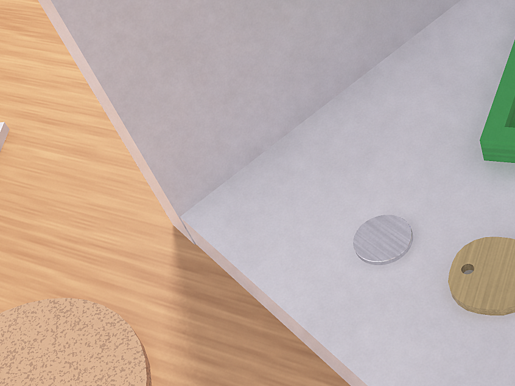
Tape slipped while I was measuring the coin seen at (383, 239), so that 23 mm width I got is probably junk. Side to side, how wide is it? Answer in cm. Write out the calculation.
Distance from the camera ≈ 30.9 cm
Edge pixels: (355, 250), (411, 228)
Size in the image = √((411 − 355)² + (250 − 228)²) = 60 px
Focal length ≈ 950 px
Real size = distance from the camera × size in the image / focal length = 30.9 × 60 / 950 = 2.0 cm
